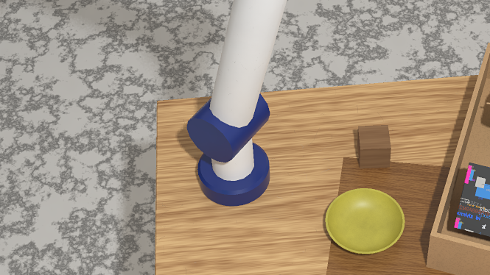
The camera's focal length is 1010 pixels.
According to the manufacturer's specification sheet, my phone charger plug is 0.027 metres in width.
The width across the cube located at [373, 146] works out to 0.05 metres.
